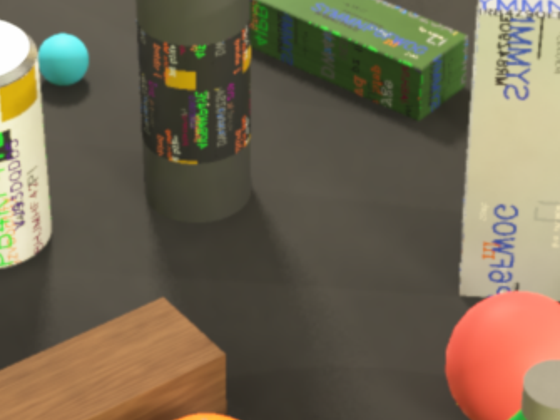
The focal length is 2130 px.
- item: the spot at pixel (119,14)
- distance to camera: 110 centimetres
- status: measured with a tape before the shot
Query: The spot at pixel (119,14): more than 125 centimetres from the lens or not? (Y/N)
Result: N
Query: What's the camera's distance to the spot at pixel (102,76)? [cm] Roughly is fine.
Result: 105 centimetres
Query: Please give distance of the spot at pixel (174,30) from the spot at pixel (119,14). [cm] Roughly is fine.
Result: 21 centimetres
